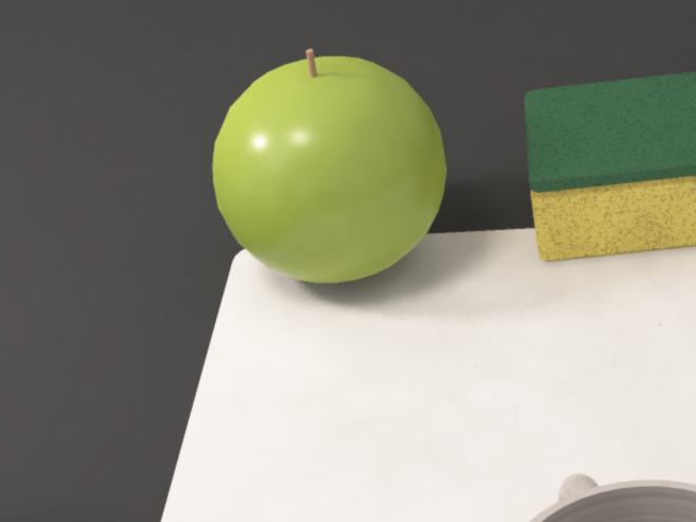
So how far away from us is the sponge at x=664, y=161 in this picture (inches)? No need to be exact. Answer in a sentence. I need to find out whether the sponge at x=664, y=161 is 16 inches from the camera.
The z-distance from the camera to the sponge at x=664, y=161 is 43 inches.
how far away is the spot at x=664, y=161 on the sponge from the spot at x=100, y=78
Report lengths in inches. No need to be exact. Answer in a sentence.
The vector from the spot at x=664, y=161 on the sponge to the spot at x=100, y=78 has a length of 11 inches.
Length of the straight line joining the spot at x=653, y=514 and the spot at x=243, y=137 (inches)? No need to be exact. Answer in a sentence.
Measured in 3D, the distance from the spot at x=653, y=514 to the spot at x=243, y=137 is 11 inches.
